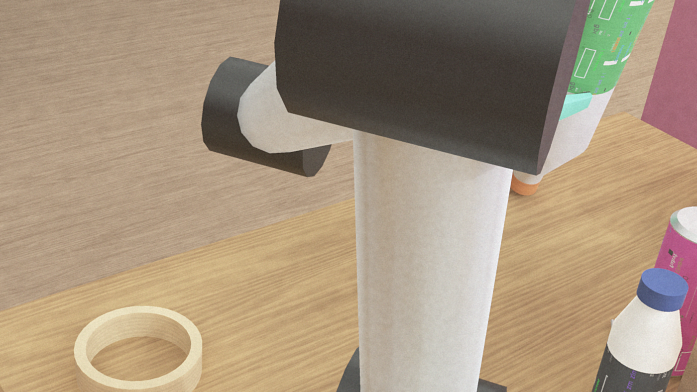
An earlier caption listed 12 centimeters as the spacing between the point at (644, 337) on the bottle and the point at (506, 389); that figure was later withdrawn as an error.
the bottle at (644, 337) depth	61.2 centimeters
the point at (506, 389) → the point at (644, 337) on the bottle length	14 centimeters
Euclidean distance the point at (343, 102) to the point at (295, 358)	46.5 centimeters
